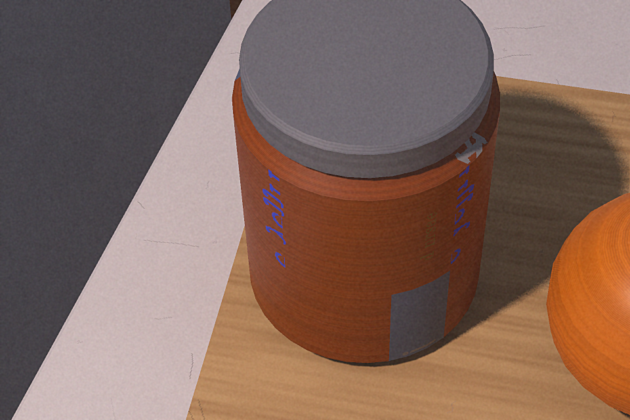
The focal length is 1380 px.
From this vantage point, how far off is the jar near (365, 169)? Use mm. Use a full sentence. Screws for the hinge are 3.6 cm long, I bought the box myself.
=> Measured from the camera, the jar near (365, 169) is 418 millimeters away.
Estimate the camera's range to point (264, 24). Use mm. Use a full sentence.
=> In camera coordinates, point (264, 24) has a depth of 444 millimeters.
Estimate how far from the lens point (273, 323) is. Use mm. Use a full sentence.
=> The depth of point (273, 323) is 509 millimeters.
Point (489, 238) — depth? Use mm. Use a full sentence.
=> The camera sees point (489, 238) at a depth of 541 millimeters.
